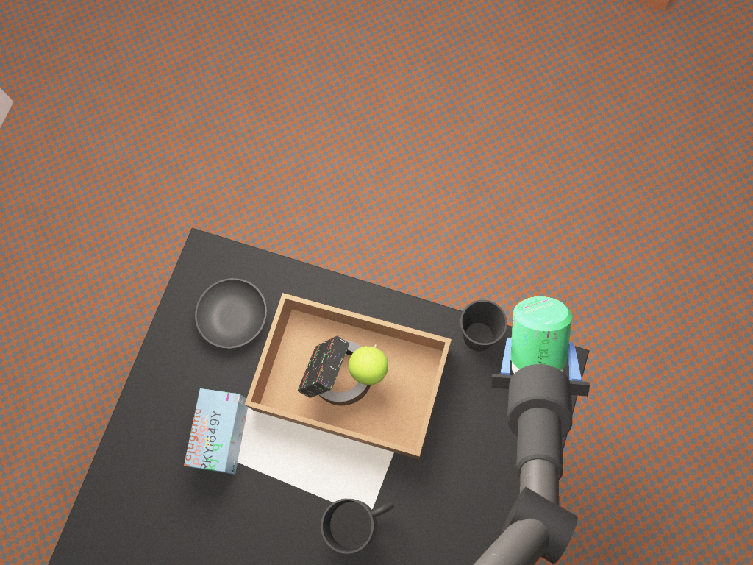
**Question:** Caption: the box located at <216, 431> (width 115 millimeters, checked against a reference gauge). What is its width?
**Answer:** 115 millimeters

